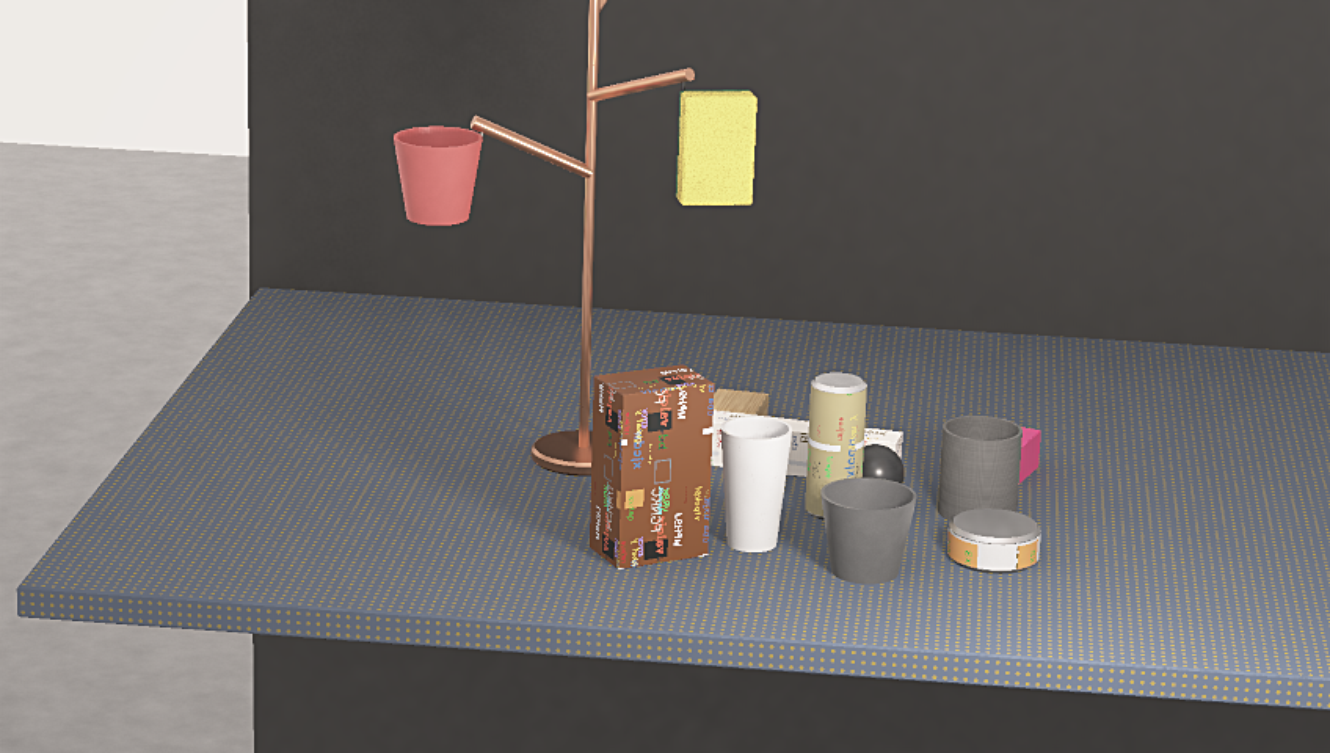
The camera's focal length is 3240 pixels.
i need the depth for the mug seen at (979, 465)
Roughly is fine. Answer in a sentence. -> It's 307 centimeters away.
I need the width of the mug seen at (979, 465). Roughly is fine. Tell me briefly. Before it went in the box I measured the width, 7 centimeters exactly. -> 7 centimeters
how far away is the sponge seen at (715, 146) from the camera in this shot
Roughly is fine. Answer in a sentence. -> That's 290 centimeters.
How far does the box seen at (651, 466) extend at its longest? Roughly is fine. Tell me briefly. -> 17 centimeters.
